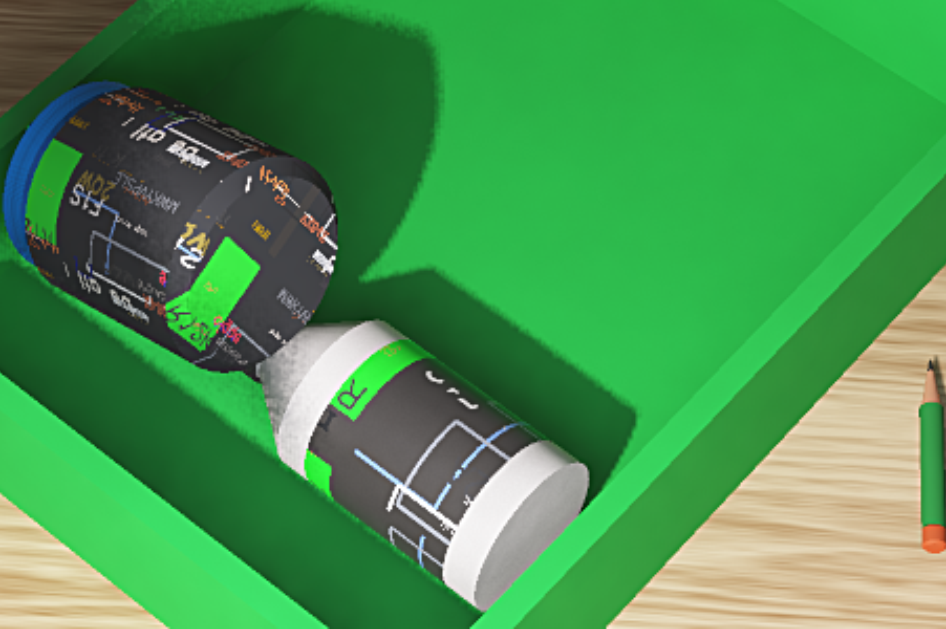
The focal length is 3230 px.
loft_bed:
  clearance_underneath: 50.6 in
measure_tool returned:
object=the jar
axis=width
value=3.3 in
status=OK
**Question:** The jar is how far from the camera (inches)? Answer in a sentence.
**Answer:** The jar sits 46.6 in from the camera.

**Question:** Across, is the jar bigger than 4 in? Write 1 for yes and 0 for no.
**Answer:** 0

